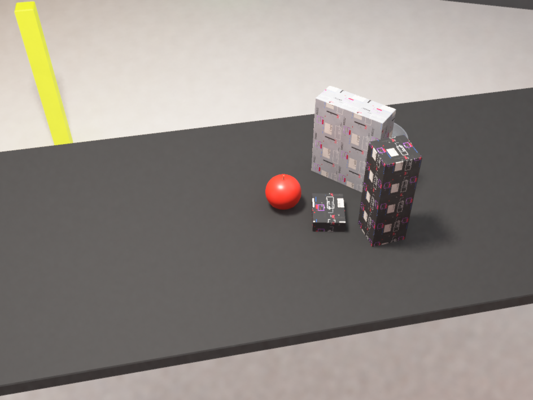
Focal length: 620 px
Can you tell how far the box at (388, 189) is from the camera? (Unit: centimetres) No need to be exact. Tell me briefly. About 112 cm.
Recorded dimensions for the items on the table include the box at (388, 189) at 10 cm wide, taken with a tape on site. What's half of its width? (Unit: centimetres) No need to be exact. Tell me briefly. Going by the figure you gave, it's 5 cm.
